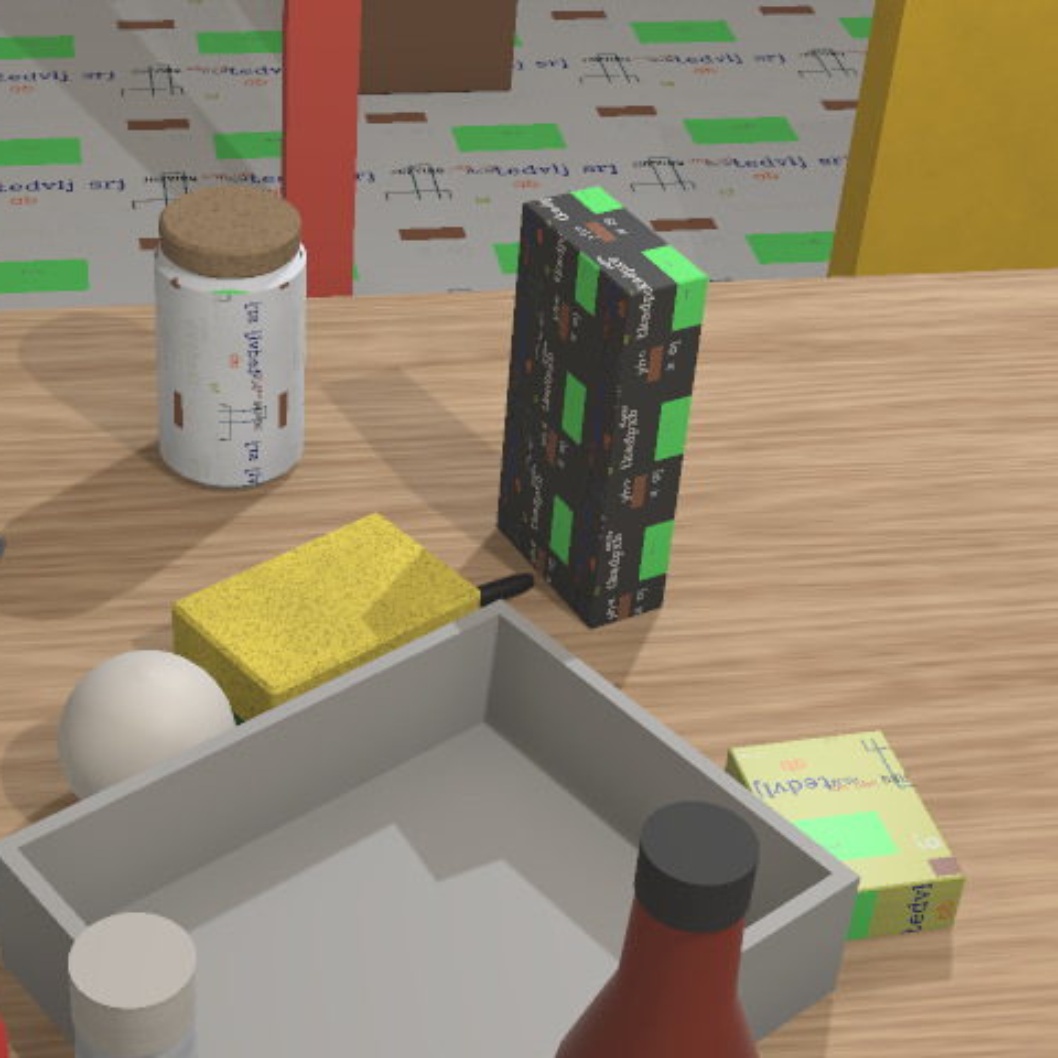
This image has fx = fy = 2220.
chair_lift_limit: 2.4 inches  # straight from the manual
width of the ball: 2.5 inches
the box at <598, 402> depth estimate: 36.8 inches
